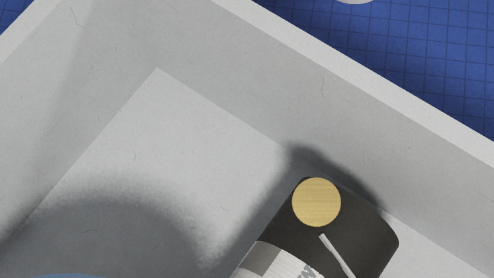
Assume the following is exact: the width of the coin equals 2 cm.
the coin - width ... 2 cm
